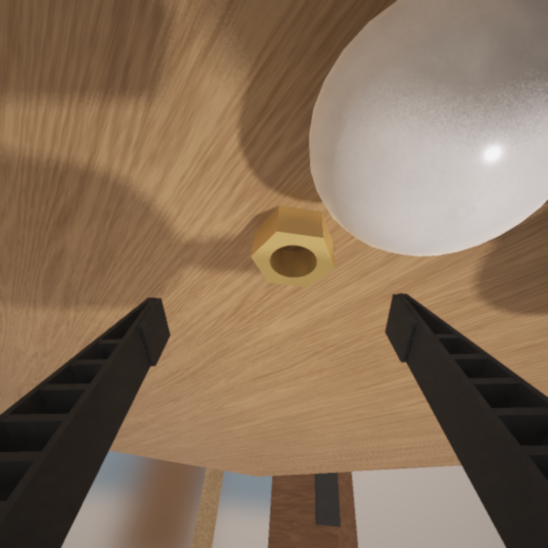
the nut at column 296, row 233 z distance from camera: 4.4in
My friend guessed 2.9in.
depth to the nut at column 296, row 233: 4.4in
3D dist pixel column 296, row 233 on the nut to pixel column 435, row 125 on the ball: 2.7in
